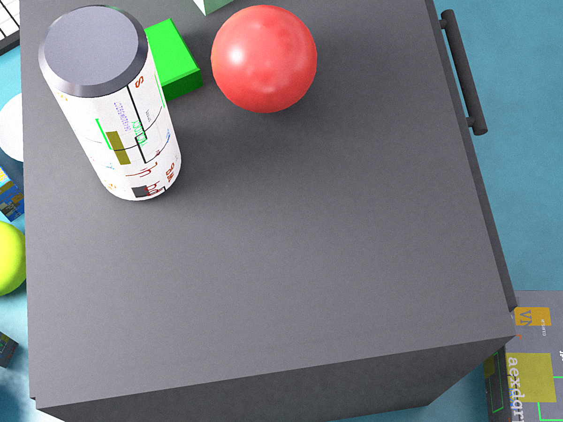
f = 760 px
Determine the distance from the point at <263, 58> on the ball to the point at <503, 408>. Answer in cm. About 40.2 cm
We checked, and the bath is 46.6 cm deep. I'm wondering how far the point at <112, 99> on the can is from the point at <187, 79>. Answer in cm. About 13.5 cm
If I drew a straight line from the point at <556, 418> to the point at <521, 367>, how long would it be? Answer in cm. About 4.9 cm
